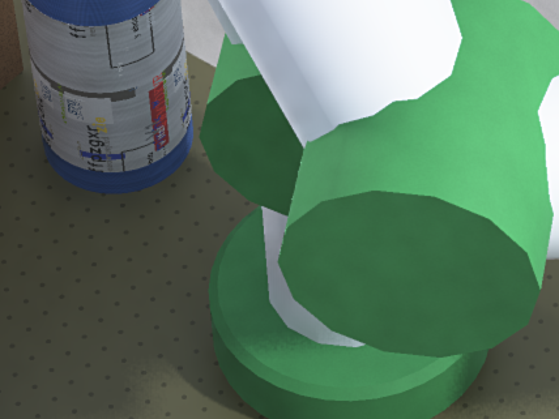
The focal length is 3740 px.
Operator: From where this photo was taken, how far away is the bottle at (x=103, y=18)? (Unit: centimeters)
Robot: The camera is separated from the bottle at (x=103, y=18) by 157 centimeters.
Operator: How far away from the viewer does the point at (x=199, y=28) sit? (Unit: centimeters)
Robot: The distance from the camera to the point at (x=199, y=28) is 210 centimeters.
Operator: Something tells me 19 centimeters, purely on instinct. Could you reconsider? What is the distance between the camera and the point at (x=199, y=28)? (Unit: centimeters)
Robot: The range from the camera to the point at (x=199, y=28) is 210 centimeters.
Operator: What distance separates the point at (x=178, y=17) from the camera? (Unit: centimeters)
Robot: Relative to the camera, the point at (x=178, y=17) sits at a depth of 161 centimeters.
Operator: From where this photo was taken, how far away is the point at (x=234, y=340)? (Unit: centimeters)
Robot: The distance between the lens and the point at (x=234, y=340) is 156 centimeters.
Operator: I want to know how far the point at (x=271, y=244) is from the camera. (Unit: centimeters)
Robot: The depth of the point at (x=271, y=244) is 154 centimeters.
